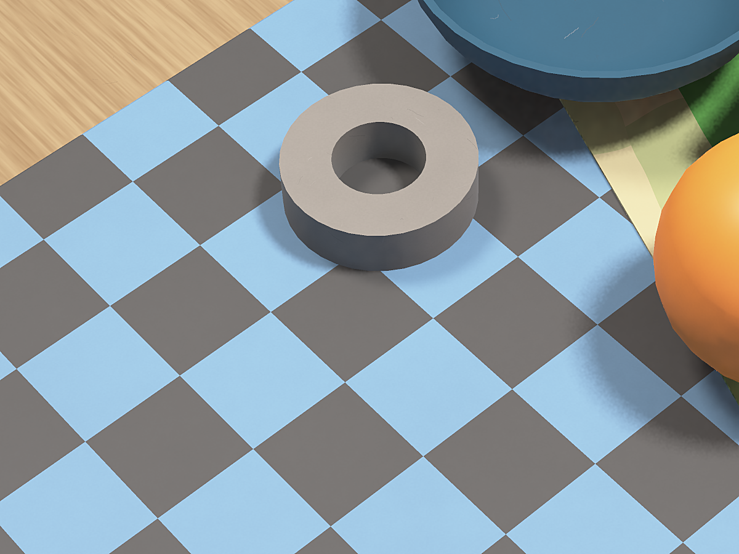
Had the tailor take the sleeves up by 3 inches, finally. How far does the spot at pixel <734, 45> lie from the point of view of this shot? Somewhere near 28.9 inches.
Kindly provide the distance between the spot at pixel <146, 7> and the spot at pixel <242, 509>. About 57.3 inches apart.
